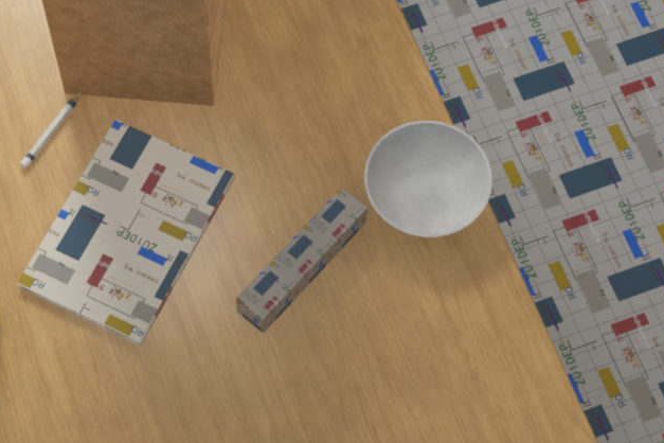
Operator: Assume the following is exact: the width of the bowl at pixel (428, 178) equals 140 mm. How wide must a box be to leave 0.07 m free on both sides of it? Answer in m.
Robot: 0.28 m.
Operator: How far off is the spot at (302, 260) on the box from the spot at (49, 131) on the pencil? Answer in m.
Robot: About 0.34 m.
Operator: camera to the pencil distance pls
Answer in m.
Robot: About 2.12 m.
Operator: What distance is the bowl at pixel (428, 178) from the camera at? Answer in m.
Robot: About 2.1 m.
